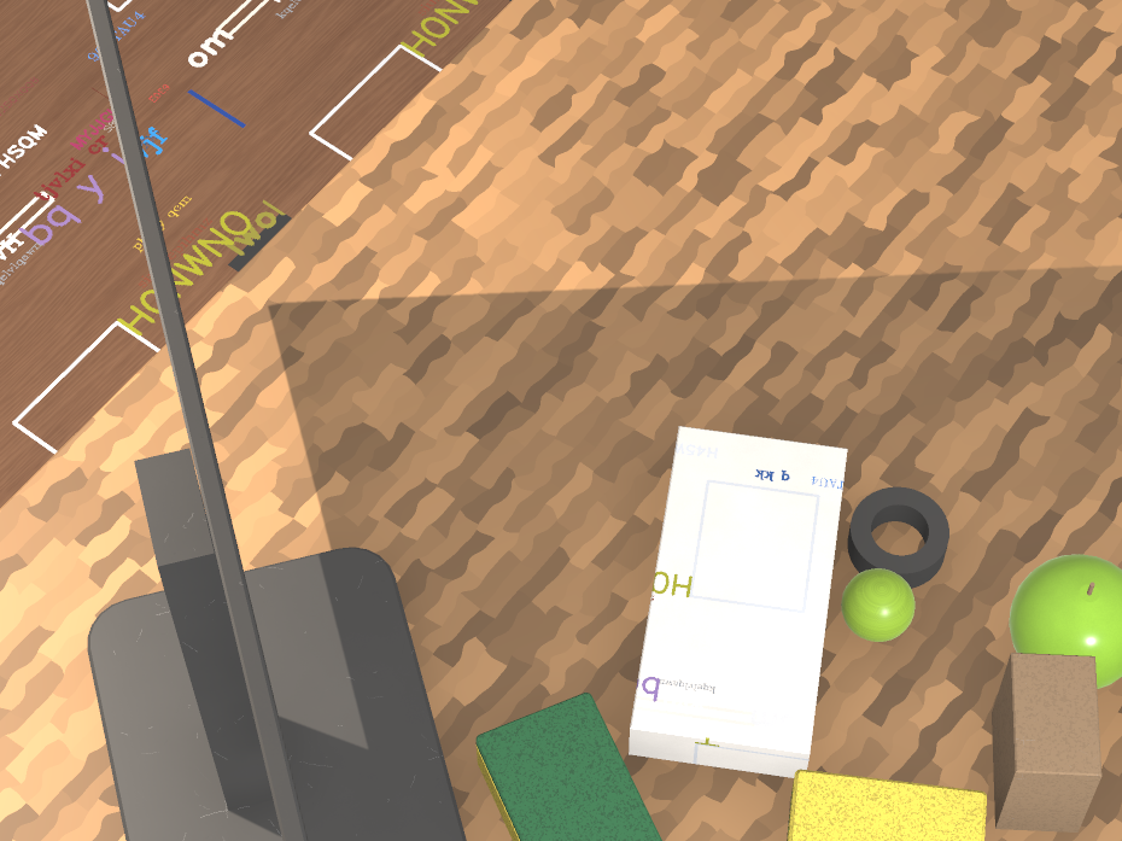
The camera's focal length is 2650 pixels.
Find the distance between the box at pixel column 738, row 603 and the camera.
Maybe 142 centimetres.
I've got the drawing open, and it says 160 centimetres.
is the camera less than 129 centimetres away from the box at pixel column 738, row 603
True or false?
false
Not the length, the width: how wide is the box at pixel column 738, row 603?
11 centimetres wide.
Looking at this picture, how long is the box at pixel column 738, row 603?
It's 21 centimetres long.
